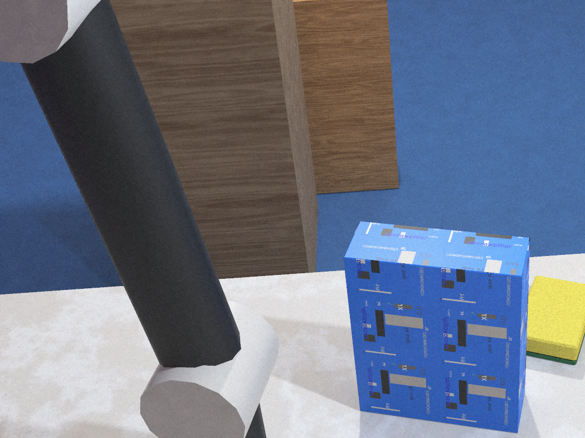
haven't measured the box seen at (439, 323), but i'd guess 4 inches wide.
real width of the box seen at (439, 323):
6.6 inches
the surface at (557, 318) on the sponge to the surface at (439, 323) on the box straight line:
8.2 inches
